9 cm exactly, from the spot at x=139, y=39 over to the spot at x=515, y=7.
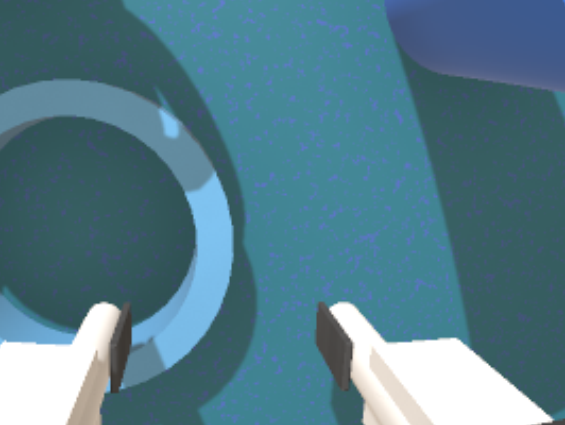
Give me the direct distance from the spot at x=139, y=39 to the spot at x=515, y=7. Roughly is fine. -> 9 cm
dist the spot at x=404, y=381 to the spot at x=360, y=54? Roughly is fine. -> 9 cm
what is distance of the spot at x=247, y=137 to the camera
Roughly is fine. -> 14 cm
